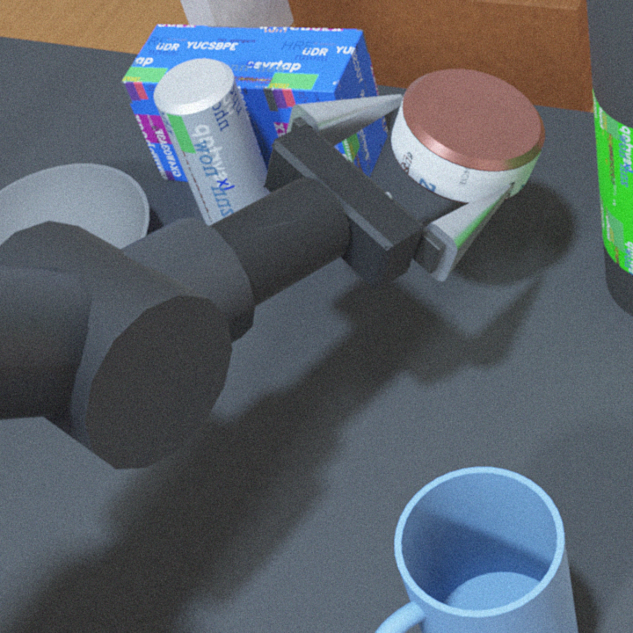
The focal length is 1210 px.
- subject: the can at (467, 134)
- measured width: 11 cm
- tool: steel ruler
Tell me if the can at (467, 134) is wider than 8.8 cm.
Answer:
yes
